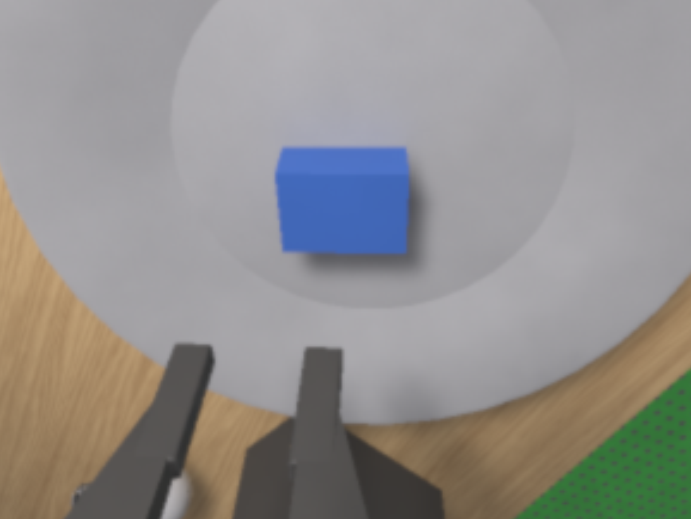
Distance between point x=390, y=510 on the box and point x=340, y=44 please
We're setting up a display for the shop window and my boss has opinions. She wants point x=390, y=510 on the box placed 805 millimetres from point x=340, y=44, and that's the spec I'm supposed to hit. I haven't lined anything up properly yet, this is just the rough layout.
around 213 millimetres

